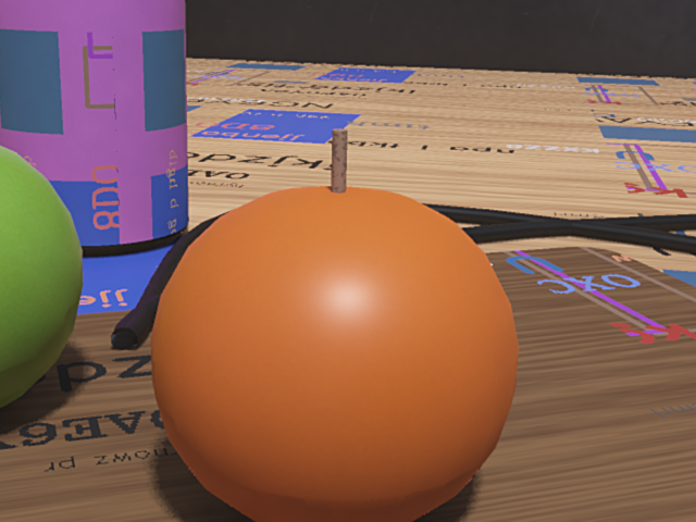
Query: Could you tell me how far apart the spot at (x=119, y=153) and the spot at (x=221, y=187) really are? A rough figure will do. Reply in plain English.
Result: Roughly 12 centimetres in a straight line.
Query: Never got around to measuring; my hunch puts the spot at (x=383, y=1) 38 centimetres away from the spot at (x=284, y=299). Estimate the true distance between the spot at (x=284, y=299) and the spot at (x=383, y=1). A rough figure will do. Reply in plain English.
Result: Somewhere around 93 centimetres.
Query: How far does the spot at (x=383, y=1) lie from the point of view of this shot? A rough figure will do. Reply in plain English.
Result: Roughly 103 centimetres from the viewpoint.
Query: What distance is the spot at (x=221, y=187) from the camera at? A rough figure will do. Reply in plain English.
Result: About 44 centimetres from the camera.
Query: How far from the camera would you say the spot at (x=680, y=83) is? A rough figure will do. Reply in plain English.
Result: About 95 centimetres.
